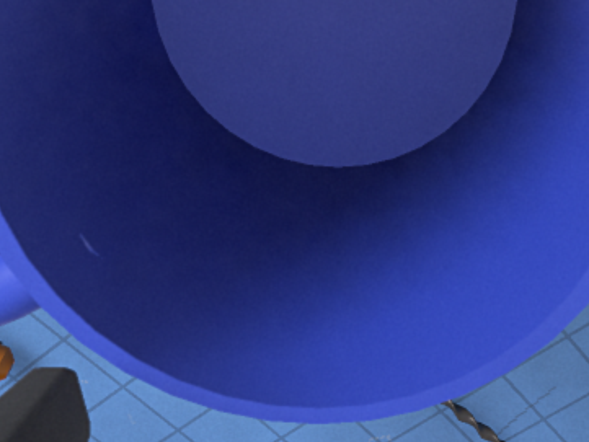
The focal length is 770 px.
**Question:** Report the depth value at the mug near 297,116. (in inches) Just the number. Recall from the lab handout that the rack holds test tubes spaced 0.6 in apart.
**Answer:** 6.9

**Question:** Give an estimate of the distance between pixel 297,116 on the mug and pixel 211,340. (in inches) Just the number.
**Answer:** 2.8

